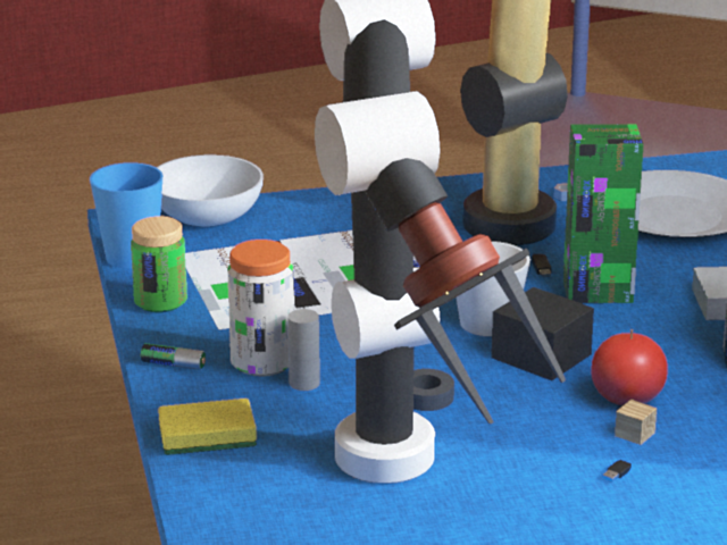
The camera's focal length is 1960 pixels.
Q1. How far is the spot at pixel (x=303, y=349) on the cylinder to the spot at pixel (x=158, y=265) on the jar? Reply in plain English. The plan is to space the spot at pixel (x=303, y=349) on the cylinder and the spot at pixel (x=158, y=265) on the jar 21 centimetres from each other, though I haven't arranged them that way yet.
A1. Roughly 25 centimetres in a straight line.

